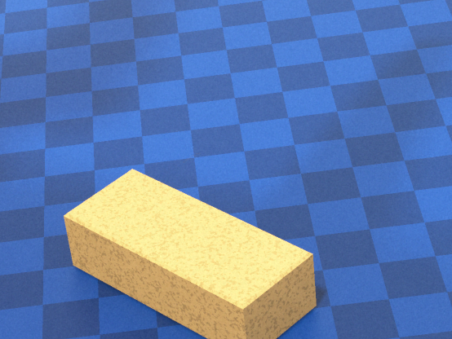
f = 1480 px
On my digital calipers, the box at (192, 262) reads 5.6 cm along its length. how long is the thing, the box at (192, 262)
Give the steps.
Real span = 5.6 cm (from the question)
There's nothing to calculate: the length is 5.6 cm.
